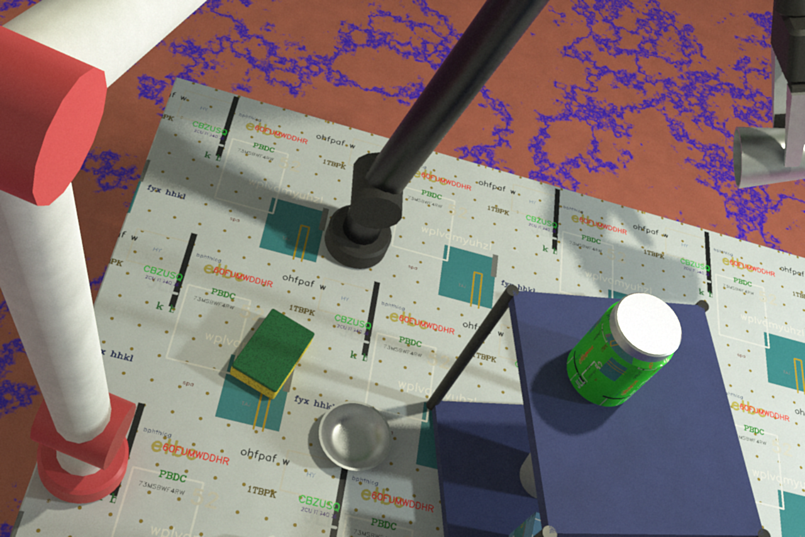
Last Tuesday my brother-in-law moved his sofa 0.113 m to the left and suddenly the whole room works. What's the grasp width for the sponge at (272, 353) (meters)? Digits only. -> 0.064
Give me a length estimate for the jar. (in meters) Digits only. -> 0.123
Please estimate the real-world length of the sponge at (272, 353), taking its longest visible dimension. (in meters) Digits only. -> 0.099
